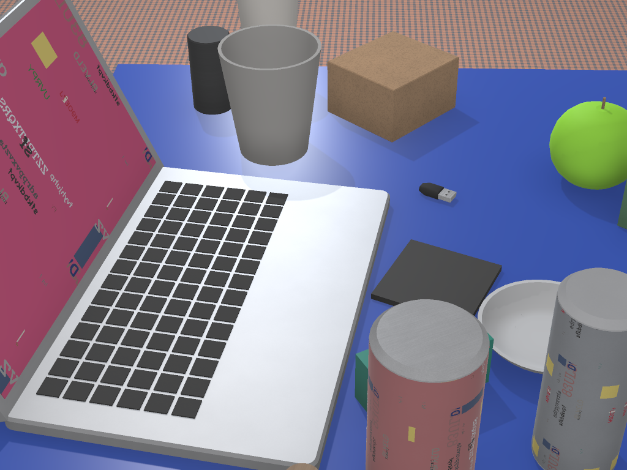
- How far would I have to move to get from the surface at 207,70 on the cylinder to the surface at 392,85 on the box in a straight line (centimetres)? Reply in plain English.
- The surface at 207,70 on the cylinder and the surface at 392,85 on the box are 18.1 cm apart.
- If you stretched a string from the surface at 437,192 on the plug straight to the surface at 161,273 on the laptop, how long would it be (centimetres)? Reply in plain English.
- Going straight from the surface at 437,192 on the plug to the surface at 161,273 on the laptop covers 25.2 cm.
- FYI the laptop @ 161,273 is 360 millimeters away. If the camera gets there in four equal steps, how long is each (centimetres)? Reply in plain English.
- It works out to 9 cm.
